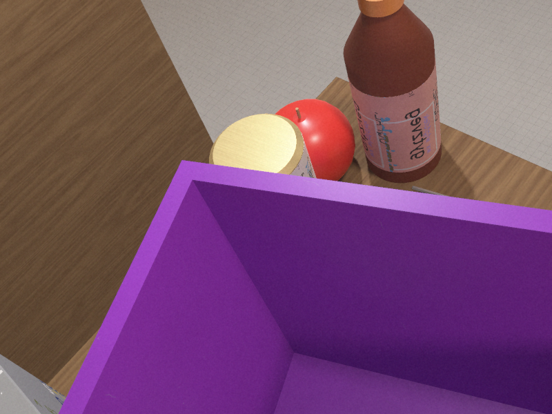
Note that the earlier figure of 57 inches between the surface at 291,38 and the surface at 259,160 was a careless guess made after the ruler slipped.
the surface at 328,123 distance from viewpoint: 20.5 inches
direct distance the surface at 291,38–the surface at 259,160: 60.5 inches
